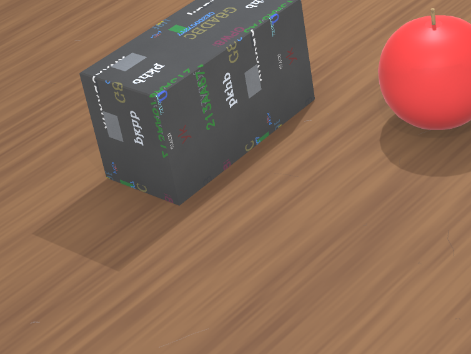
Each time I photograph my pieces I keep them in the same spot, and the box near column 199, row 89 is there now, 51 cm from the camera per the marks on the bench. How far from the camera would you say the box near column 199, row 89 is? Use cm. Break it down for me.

Distance from the camera = 51.0 cm (given)
No estimate is needed, so the answer is 51.0 cm.
